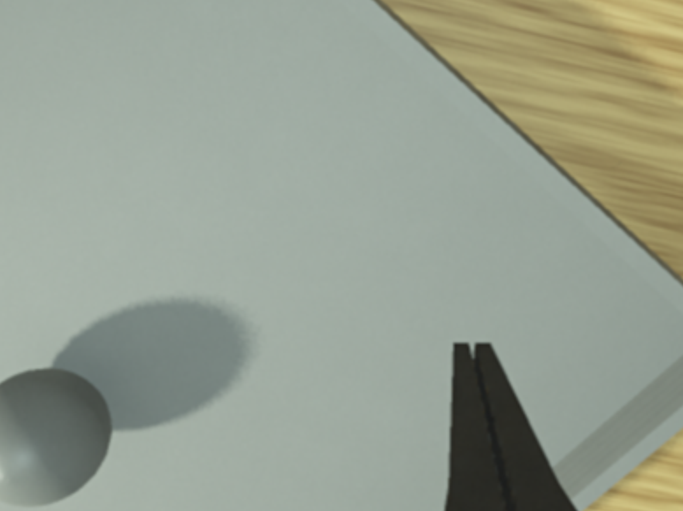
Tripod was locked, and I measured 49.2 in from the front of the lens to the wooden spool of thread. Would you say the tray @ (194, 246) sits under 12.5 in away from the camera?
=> yep
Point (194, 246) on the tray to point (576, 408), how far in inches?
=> 5.5 in
